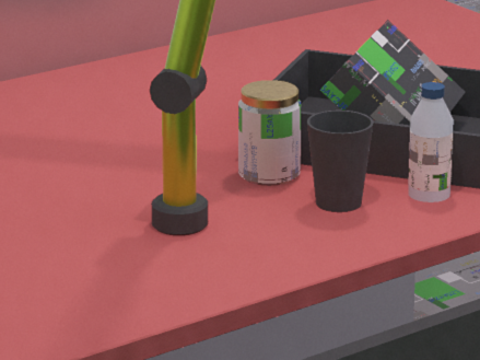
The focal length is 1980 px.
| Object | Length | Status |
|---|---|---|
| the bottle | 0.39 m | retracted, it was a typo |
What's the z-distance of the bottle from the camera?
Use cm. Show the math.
Actual size: about 15.8 cm
Opposite edges: (429, 201), (433, 82)
Apparent size = sqrt((433 - 429)^2 + (201 - 82)^2) = 119 px
Depth = focal length * actual size / apparent size = 1980 * 15.8 / 119 = 262.9 cm
